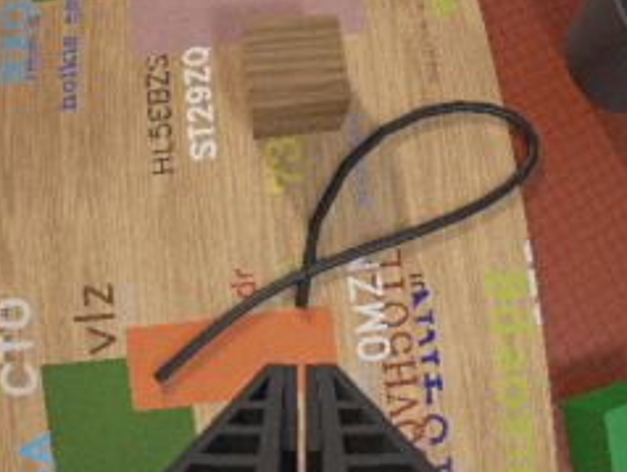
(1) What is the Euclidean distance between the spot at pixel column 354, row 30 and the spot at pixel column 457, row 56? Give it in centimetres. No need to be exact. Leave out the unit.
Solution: 6
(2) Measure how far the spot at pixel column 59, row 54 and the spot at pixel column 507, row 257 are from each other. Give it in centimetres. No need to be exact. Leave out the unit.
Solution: 26
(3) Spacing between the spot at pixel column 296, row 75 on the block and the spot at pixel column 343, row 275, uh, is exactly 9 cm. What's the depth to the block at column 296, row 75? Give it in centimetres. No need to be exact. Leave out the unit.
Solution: 24
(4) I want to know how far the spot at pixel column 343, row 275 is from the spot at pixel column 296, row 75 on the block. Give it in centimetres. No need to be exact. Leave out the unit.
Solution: 9
